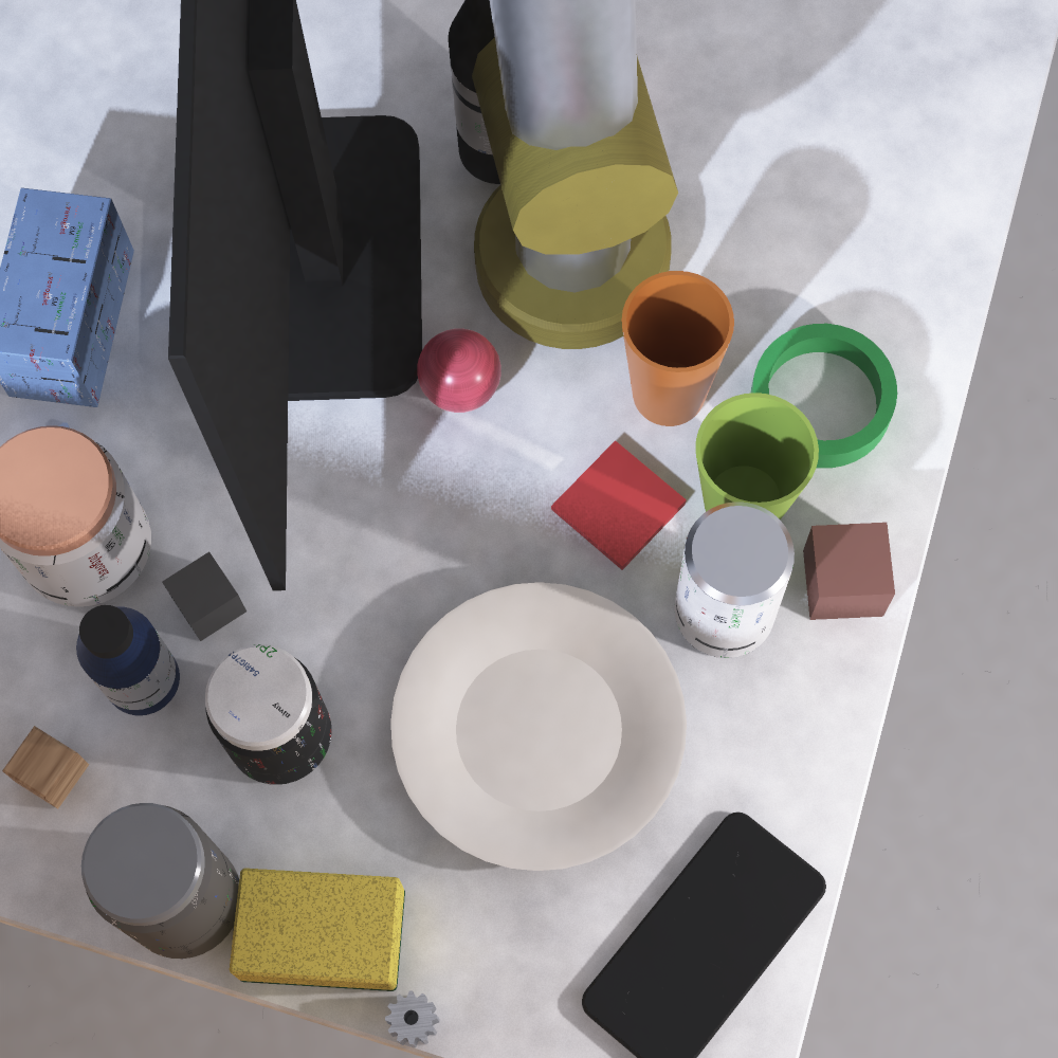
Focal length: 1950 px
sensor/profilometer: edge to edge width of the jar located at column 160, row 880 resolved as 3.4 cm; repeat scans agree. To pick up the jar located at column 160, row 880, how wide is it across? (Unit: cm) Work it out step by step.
Real span = 3.4 cm, as given
Answer: 3.4 cm
